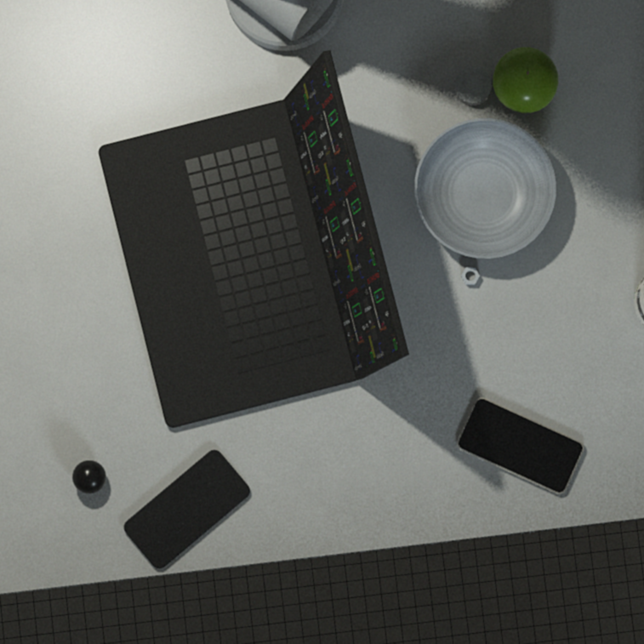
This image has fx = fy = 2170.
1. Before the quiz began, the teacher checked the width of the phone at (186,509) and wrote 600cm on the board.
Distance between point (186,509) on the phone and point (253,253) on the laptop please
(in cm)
31cm
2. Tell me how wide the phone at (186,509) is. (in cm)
Roughly 7cm. The 600cm figure must have the wrong number or unit.
